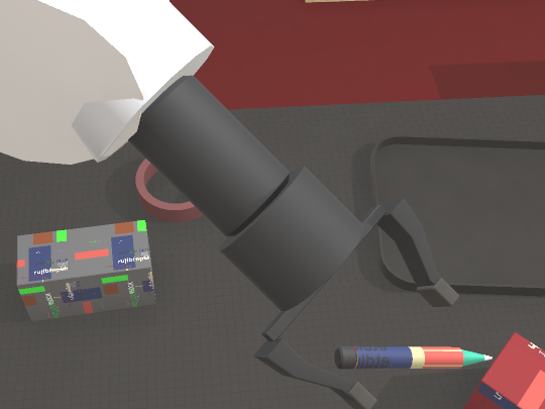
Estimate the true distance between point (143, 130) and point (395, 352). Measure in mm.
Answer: 172 mm
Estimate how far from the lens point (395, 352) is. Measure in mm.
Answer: 404 mm
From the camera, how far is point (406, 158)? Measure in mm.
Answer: 956 mm
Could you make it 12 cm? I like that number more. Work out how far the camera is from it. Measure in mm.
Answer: 956 mm
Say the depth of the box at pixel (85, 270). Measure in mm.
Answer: 756 mm
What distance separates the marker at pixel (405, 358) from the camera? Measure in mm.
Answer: 404 mm
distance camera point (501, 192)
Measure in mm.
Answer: 931 mm
